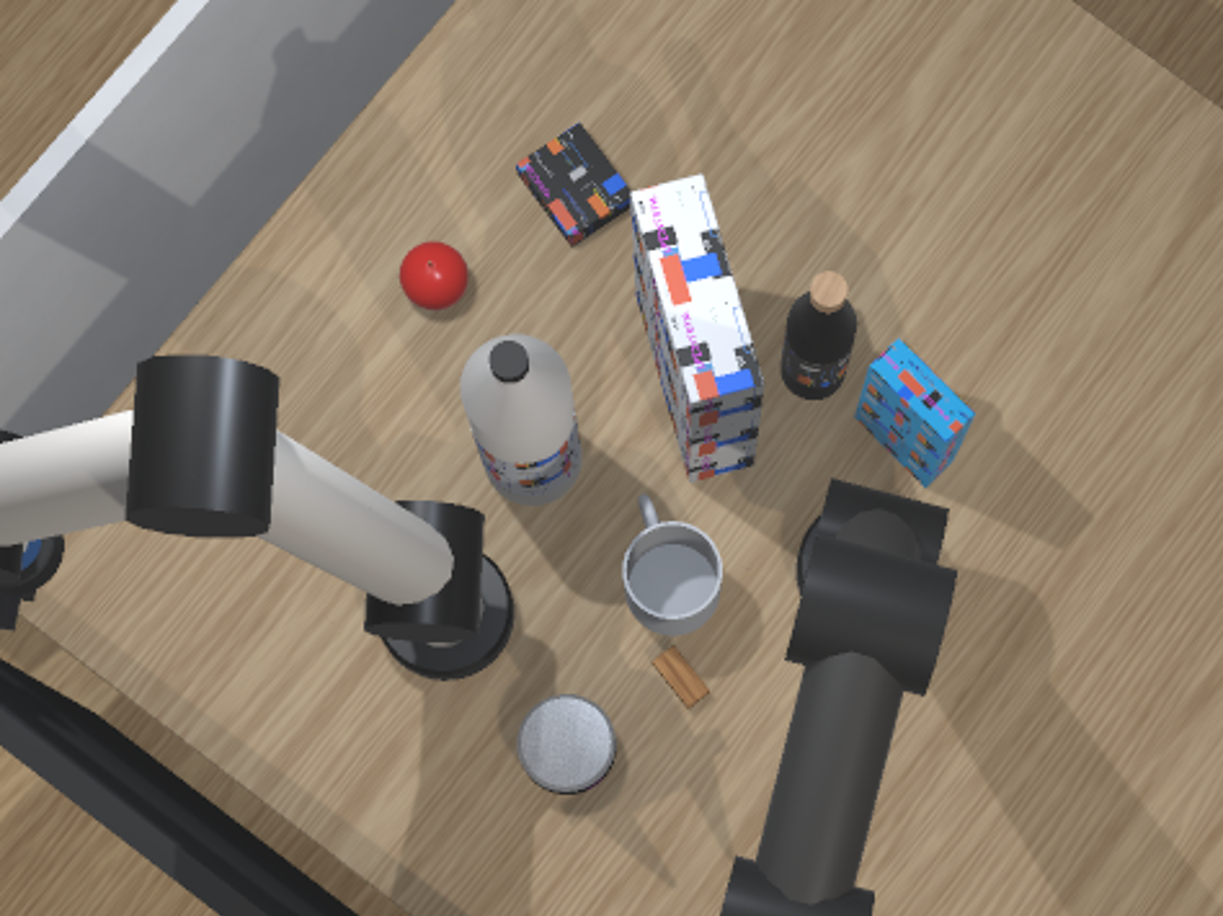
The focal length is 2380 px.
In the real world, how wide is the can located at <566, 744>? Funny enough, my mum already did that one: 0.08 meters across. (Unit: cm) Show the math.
True size = 8.0 cm (your figure)
There's nothing to calculate: the width is 8.0 cm.
